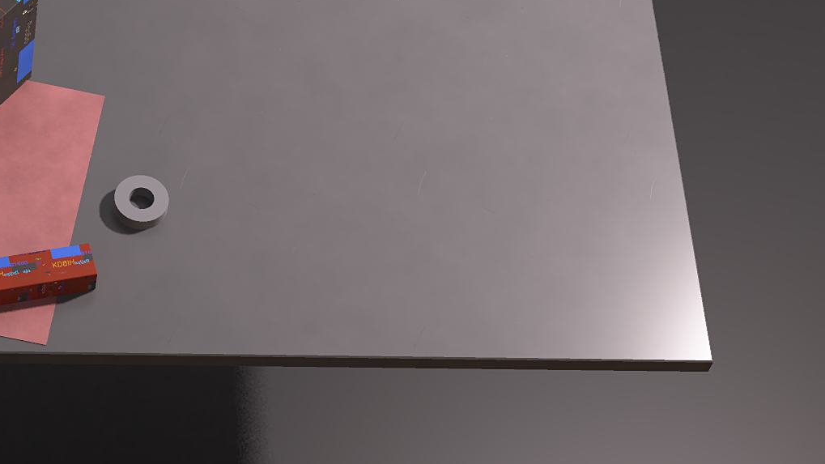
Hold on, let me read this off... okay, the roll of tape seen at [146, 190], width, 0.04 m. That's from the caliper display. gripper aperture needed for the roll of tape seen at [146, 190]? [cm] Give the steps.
Physical size = 4.0 cm (from the question)
So the width is 4.0 cm.
